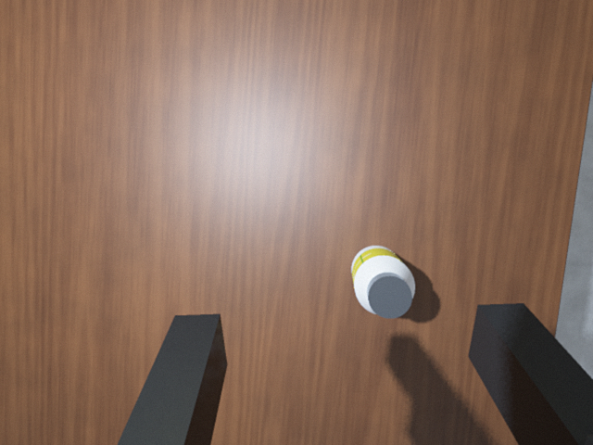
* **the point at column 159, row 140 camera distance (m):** 0.369
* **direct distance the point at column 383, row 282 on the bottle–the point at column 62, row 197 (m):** 0.323
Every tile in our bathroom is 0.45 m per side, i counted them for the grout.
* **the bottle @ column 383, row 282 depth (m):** 0.266
